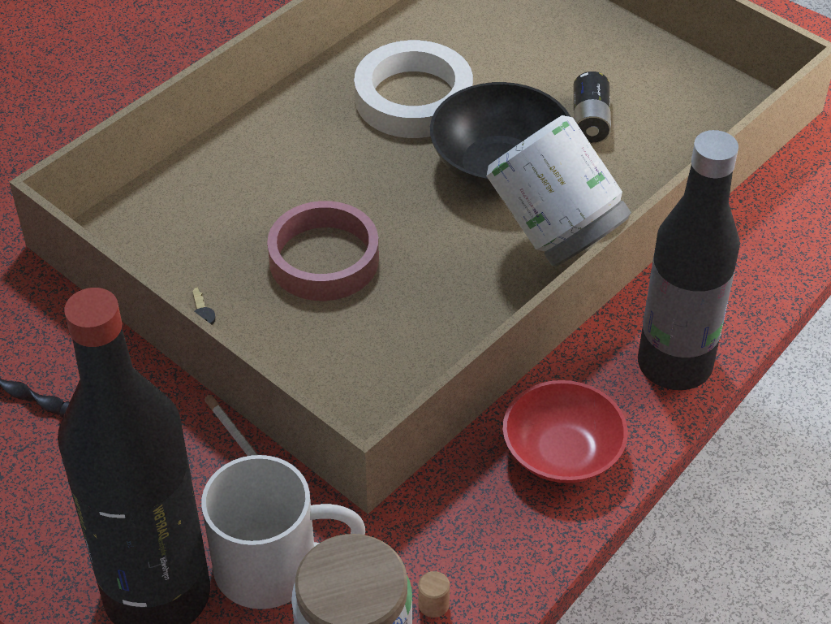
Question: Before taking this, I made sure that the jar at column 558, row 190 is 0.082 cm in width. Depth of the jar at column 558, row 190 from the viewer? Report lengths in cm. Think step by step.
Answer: 0.082 cm can't be right, so I'll go by the picture.
Real size ≈ 8.2 cm
Opposite edges: (516, 220), (602, 162)
Size in pixels = √((602 - 516)² + (220 - 162)²) = 104 px
Focal length ≈ 1600 px
Distance from the camera = focal length × real size / size in pixels = 1600 × 8.2 / 104 = 126.2 cm
